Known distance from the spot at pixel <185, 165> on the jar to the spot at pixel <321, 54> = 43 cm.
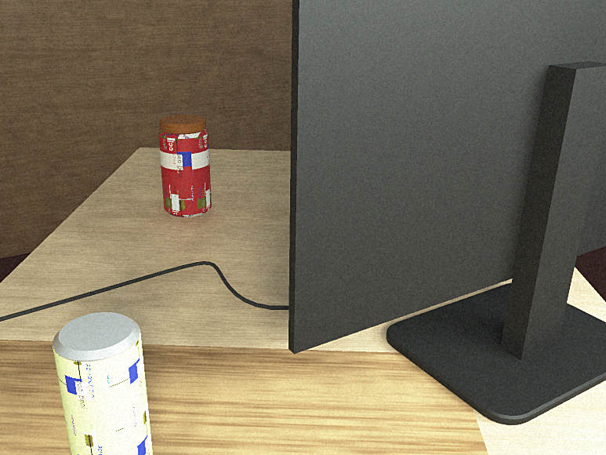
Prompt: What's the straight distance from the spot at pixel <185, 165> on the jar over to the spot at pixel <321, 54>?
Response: 43 cm

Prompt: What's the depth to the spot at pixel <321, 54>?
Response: approximately 29.6 cm

